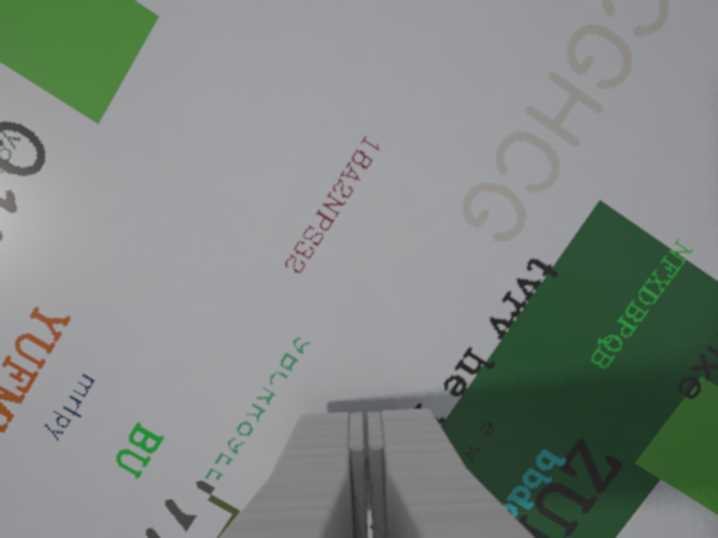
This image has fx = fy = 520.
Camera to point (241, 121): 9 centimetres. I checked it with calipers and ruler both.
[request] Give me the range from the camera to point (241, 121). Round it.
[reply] That's given as 9 centimetres.
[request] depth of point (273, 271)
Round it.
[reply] Depth: 9 centimetres.
